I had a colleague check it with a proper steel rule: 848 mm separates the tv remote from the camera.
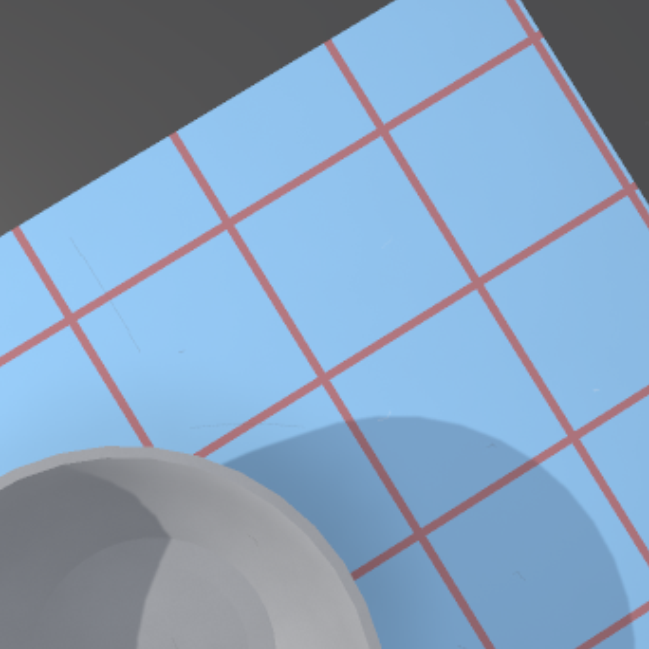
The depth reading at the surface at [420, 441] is 243 mm.
